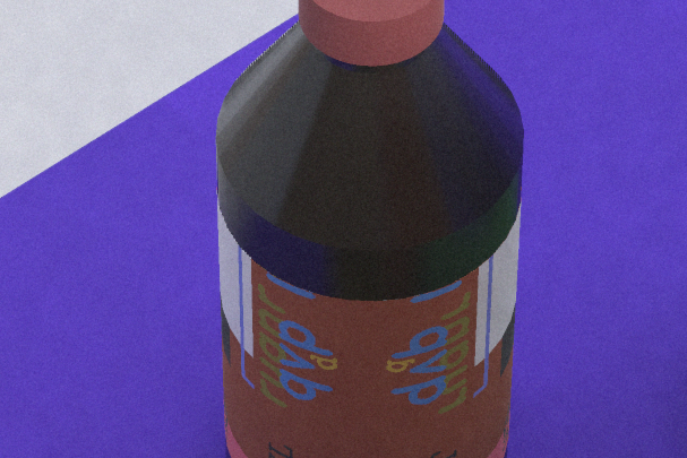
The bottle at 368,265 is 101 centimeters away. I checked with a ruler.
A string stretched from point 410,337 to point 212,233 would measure 17 centimeters.
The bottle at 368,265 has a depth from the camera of 101 centimeters.
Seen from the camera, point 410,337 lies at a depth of 103 centimeters.
